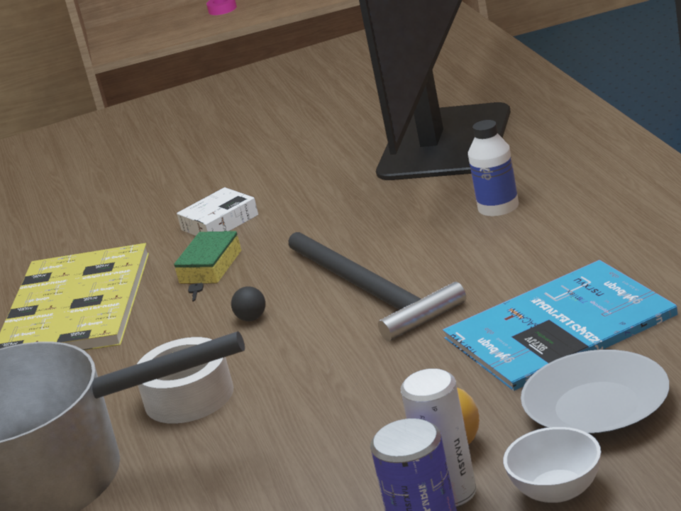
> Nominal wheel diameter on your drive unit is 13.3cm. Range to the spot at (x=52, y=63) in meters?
Approximately 4.14 metres.
